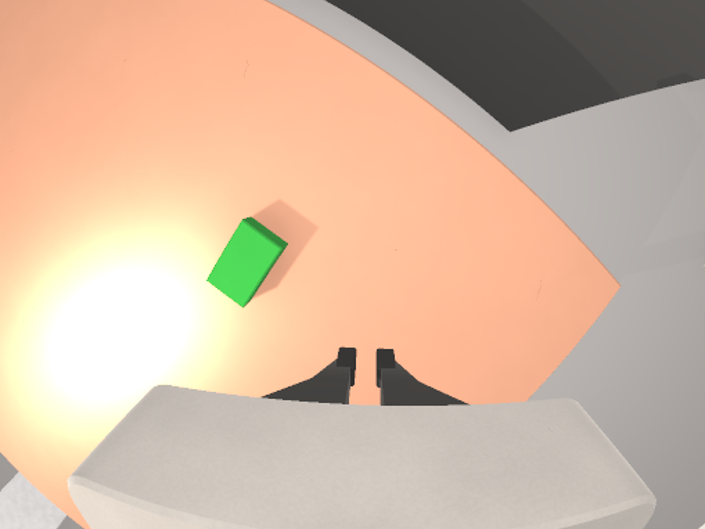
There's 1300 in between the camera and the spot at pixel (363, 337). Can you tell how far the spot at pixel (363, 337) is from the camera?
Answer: Roughly 11 in. The 1300 in figure must have the wrong number or unit.
